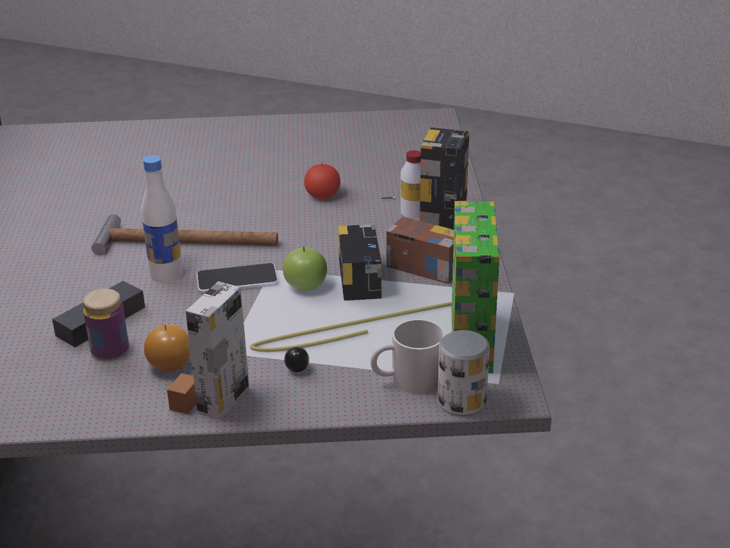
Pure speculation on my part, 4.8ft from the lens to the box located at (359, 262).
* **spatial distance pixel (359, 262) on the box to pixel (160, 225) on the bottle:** 1.2ft
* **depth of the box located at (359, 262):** 6.3ft
